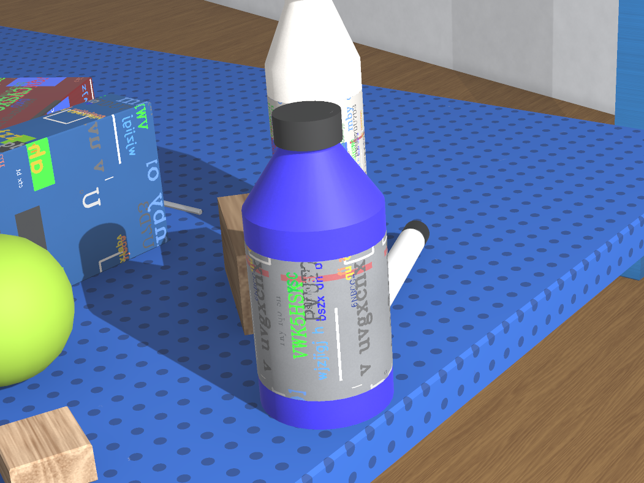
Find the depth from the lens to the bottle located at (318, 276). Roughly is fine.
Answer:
51 cm.
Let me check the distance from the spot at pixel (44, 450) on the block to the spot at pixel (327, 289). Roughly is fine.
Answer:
14 cm.
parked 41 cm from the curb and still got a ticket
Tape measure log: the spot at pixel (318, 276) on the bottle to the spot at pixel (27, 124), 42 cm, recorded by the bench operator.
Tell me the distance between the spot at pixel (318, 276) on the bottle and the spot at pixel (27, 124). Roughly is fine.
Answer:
42 cm.
